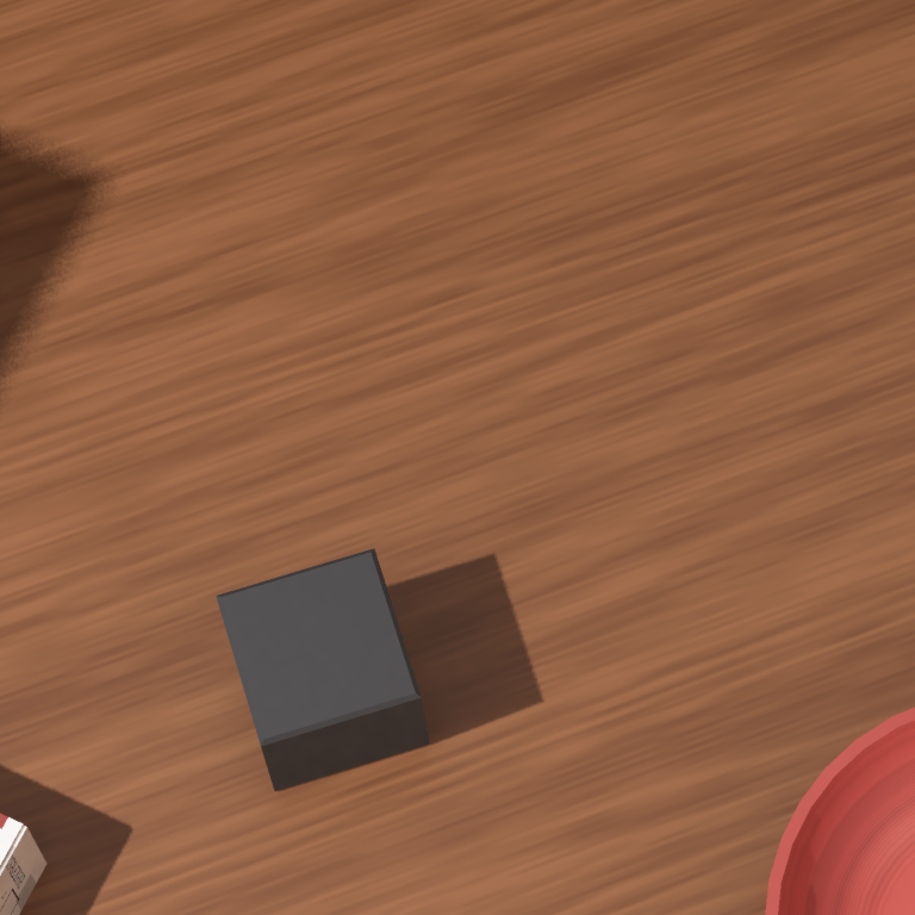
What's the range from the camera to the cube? ~89.2 cm
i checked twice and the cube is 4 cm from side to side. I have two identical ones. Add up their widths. 8 cm
